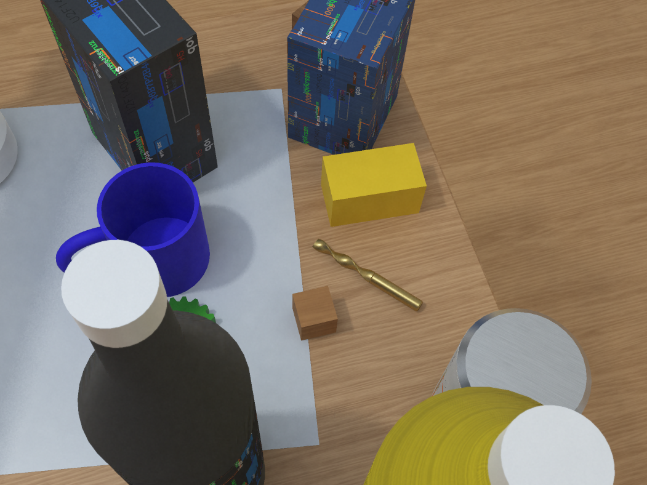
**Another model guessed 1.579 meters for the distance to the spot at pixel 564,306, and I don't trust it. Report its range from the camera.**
About 1.441 meters.

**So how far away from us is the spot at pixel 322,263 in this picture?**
About 0.58 meters.

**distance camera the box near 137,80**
About 0.475 meters.

